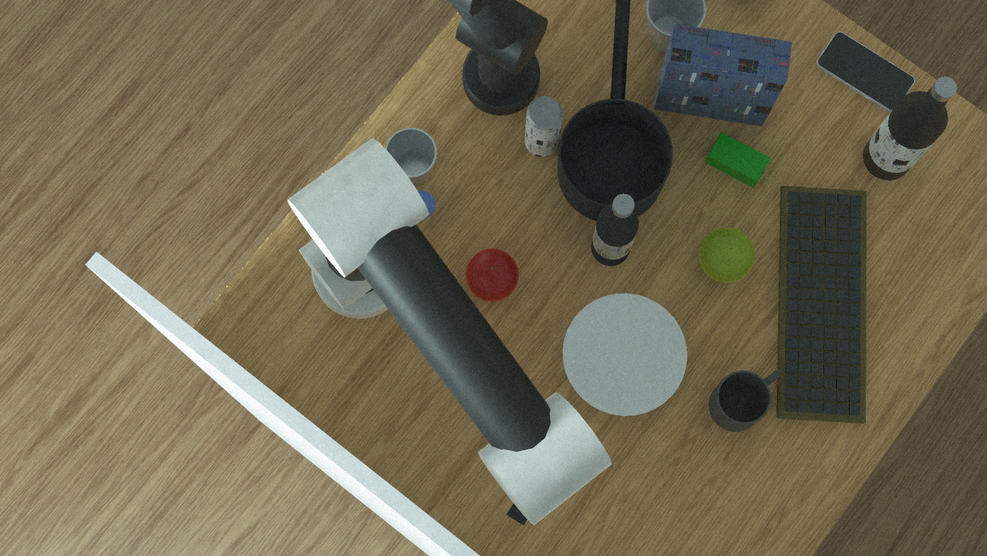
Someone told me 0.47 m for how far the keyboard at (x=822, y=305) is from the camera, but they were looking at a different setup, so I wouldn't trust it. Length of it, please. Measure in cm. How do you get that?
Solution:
Distance: about 219.8 cm
Endpoints: (820, 421), (824, 188)
Apparent span = sqrt((824 - 820)^2 + (421 - 188)^2) = 233 px
Focal length: about 1460 px
Physical span = distance * apparent span / focal length = 219.8 * 233 / 1460 = 35.1 cm
